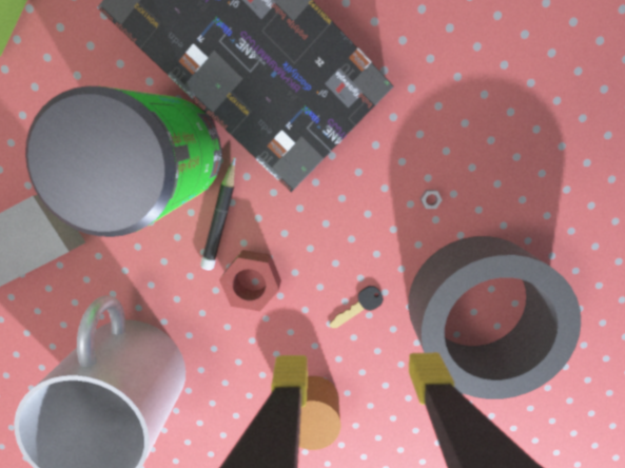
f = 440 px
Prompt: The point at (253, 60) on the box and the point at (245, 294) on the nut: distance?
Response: 16.7 centimeters

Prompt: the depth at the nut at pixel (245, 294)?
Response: 33.3 centimeters

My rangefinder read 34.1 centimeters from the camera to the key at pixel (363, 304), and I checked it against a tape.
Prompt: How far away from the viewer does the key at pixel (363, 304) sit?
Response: 34.1 centimeters

